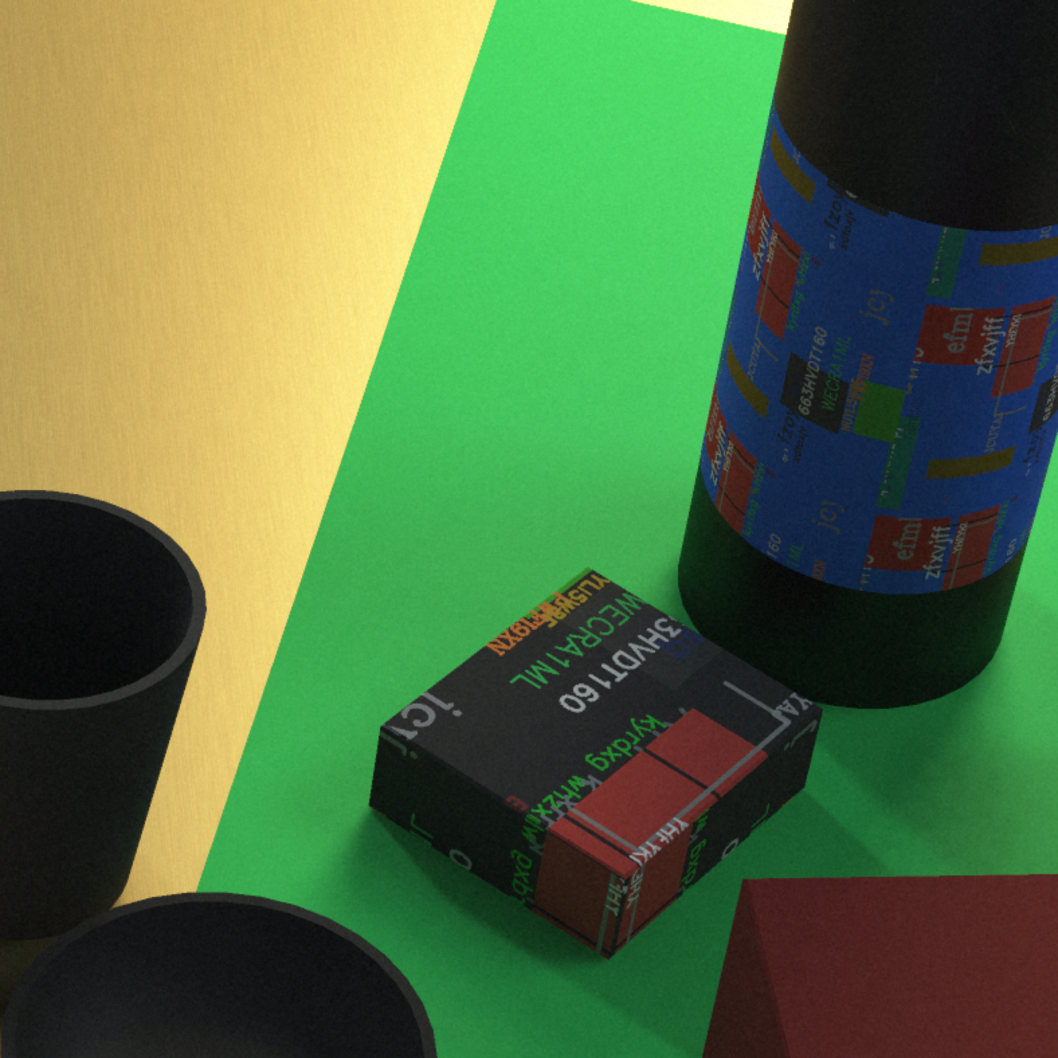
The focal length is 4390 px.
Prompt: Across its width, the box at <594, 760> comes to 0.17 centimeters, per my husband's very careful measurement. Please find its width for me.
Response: 0.17 centimeters can't be right. It looks like about 8.1 centimeters.

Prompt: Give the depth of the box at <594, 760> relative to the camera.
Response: 105.6 centimeters

